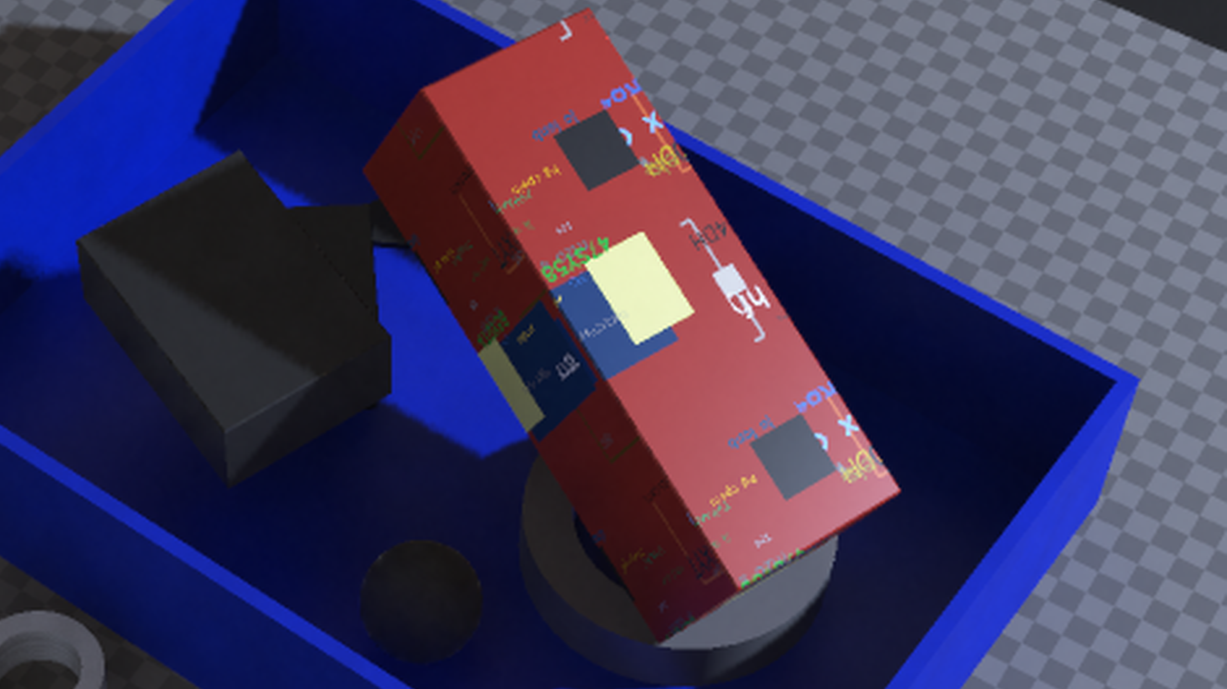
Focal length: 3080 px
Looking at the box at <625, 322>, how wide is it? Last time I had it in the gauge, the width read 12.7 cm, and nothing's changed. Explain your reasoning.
True size ≈ 12.7 cm, as given
There's nothing to calculate: the width is 12.7 cm.
